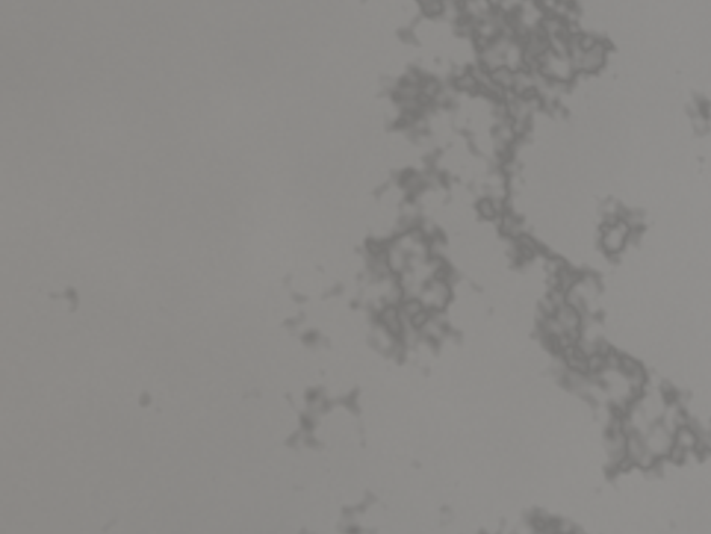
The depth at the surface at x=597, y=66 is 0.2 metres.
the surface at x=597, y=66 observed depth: 0.2 metres
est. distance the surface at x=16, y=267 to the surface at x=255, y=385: 0.04 metres
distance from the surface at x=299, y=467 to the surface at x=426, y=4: 0.08 metres
